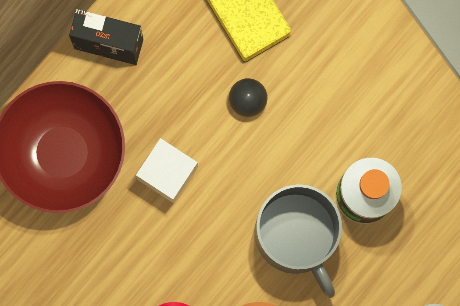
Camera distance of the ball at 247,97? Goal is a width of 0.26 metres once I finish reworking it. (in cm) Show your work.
Physical size ≈ 4.2 cm
Edge pixels: (228, 97), (267, 97)
Size in the image = 267 - 228 = 39 px
Focal length ≈ 1880 px
Depth = focal length * physical size / size in the image = 1880 * 4.2 / 39 = 202.5 cm
